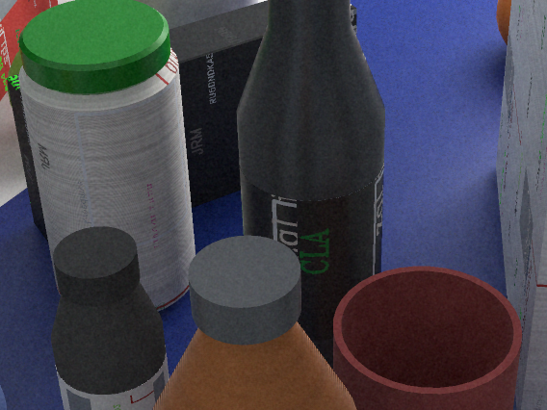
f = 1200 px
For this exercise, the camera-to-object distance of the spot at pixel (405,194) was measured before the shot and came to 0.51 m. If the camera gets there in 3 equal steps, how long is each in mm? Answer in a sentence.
Going by the figure you gave, it's 170 mm.
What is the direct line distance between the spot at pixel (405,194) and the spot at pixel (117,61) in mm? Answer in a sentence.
Measured in 3D, the distance from the spot at pixel (405,194) to the spot at pixel (117,61) is 168 mm.
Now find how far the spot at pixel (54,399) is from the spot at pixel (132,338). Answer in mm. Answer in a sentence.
A string stretched from the spot at pixel (132,338) to the spot at pixel (54,399) would measure 97 mm.
